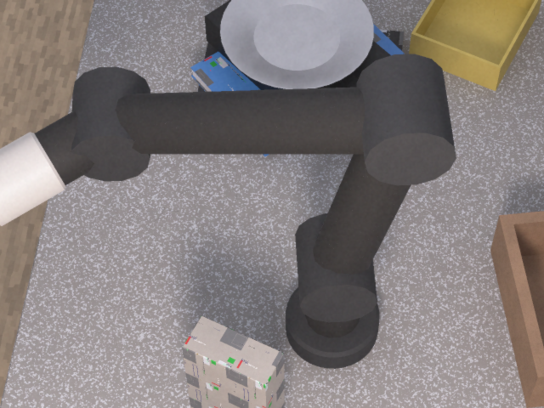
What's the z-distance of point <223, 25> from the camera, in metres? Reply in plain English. Roughly 1.58 m from the viewpoint.
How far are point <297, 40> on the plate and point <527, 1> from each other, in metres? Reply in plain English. The distance is about 0.33 m.
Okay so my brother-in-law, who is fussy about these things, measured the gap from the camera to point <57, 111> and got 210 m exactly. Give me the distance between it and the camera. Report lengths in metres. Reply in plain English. 210 m can't be right. It looks like about 2.61 m.
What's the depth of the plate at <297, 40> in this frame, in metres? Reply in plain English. Maybe 1.59 m.
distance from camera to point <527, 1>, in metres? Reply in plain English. Somewhere near 1.7 m.
